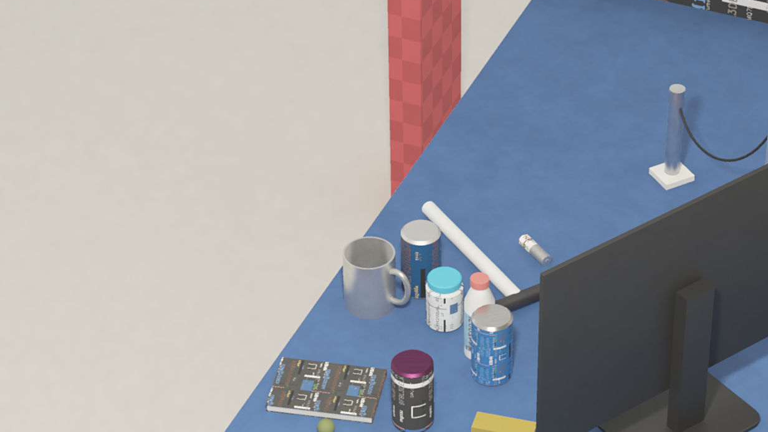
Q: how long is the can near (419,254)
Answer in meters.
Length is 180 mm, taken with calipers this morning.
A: 0.18 meters.
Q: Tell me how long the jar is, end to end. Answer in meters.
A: 0.14 meters.
